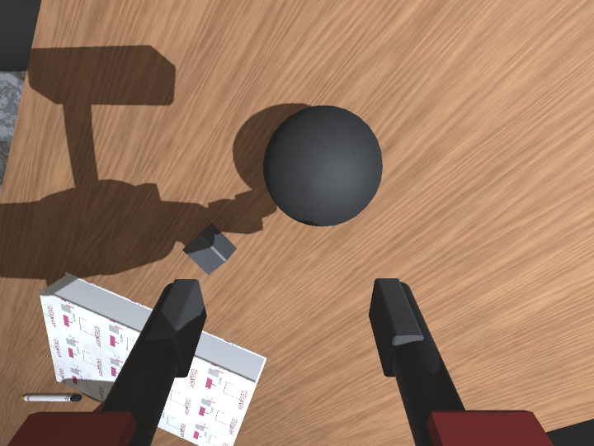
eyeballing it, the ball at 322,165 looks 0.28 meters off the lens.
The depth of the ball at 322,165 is 0.138 meters.
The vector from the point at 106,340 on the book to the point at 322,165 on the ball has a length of 0.308 meters.
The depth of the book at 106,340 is 0.309 meters.
